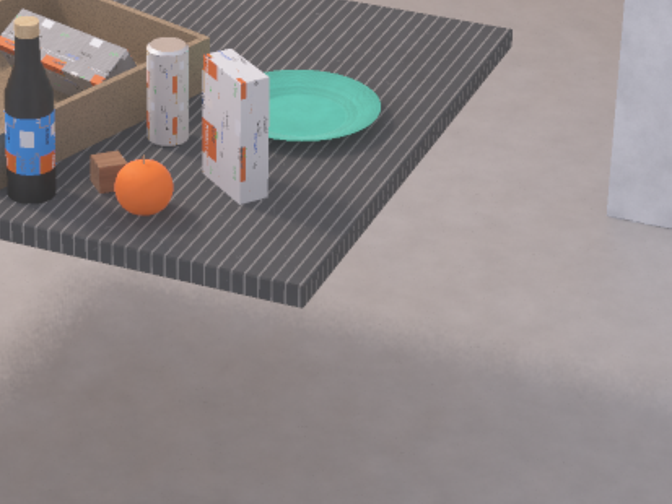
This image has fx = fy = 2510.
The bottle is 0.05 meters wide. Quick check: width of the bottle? 0.05 meters
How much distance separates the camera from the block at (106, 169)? 2.71 meters
